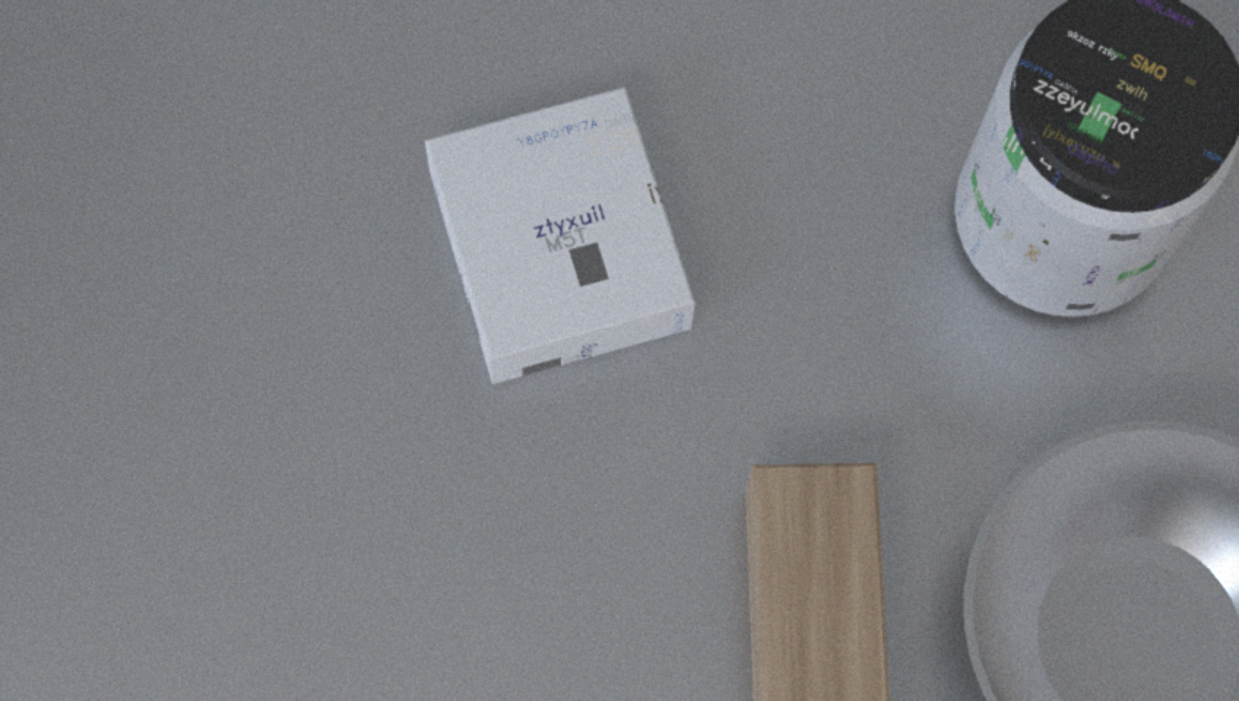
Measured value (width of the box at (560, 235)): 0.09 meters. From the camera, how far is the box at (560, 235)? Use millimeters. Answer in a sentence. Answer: Measured from the camera, the box at (560, 235) is 1033 millimeters away.
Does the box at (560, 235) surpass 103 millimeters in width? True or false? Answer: False.
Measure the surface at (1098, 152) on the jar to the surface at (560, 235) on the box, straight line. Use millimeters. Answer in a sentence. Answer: A string stretched from the surface at (1098, 152) on the jar to the surface at (560, 235) on the box would measure 230 millimeters.
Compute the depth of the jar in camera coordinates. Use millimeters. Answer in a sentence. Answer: The jar has a depth from the camera of 937 millimeters.
